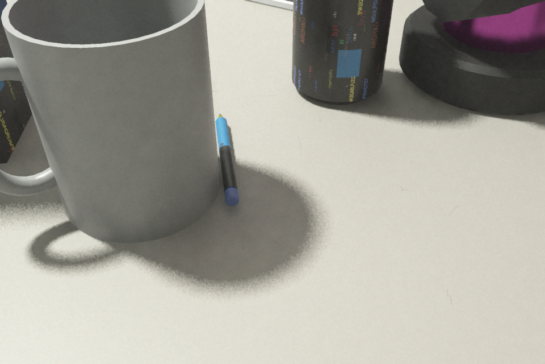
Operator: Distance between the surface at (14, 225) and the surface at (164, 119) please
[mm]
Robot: 117 mm
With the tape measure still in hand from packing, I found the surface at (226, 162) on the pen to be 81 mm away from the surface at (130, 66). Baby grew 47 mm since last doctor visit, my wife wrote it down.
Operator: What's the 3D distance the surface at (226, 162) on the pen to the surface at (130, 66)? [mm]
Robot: 81 mm
